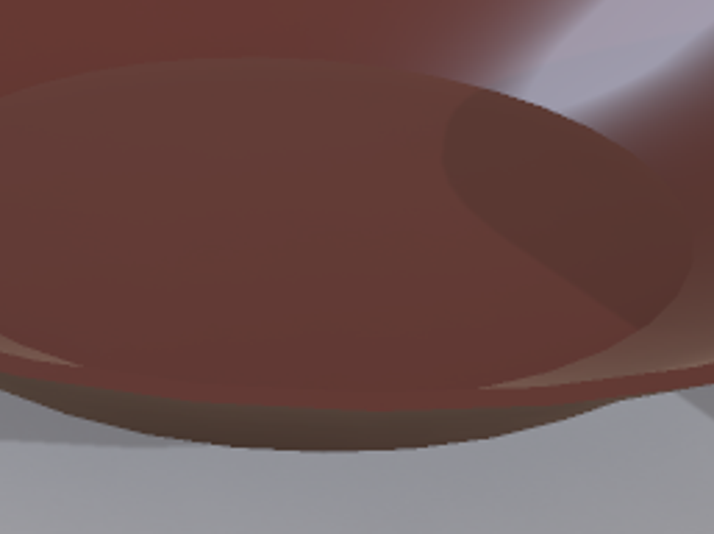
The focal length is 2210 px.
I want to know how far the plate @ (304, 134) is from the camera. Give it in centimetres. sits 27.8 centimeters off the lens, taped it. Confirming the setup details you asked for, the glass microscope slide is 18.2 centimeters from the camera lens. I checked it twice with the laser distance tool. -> 27.8
